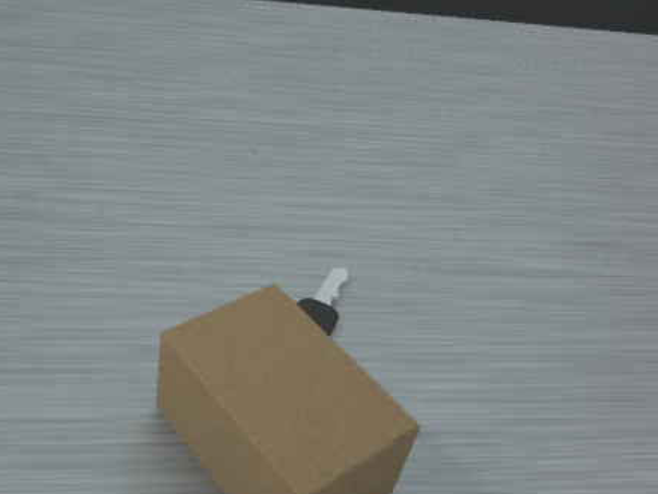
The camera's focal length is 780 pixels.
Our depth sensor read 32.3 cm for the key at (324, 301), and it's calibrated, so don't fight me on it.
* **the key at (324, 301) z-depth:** 32.3 cm
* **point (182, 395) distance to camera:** 24.9 cm
